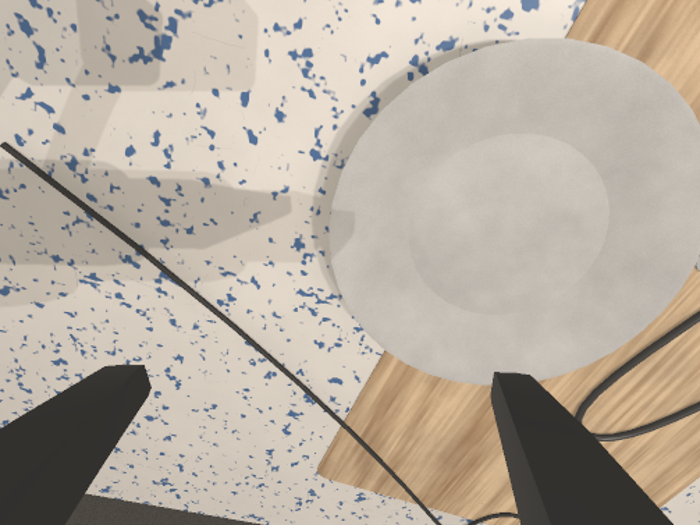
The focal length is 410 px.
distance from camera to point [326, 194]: 23 cm.
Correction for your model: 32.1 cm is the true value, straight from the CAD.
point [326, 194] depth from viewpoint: 32.1 cm.
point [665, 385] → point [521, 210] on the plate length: 25.7 cm.
